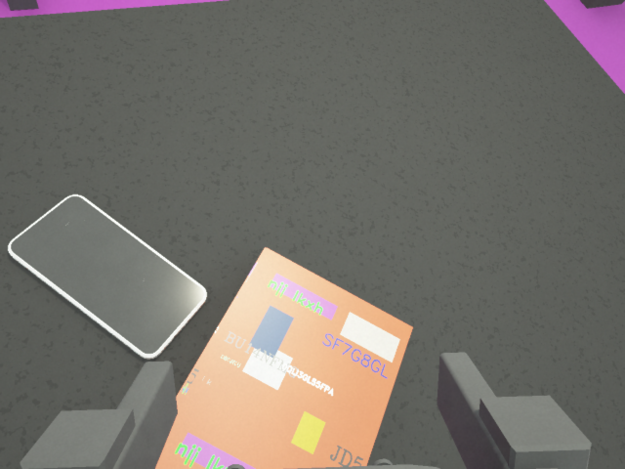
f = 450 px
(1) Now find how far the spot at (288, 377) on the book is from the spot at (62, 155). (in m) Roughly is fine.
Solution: They're about 0.27 metres apart.
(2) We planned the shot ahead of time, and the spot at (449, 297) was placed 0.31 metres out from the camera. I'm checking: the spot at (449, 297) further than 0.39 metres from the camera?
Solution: nope
